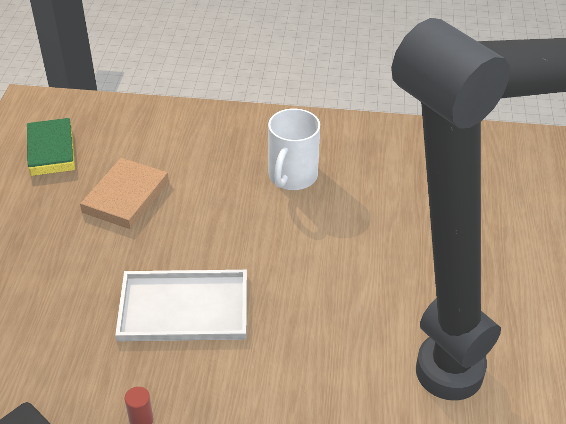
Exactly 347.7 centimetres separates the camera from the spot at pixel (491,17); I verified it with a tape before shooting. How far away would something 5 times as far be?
1738.5 centimetres
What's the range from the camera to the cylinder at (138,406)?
102.5 centimetres
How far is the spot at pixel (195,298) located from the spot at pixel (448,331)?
35.9 centimetres
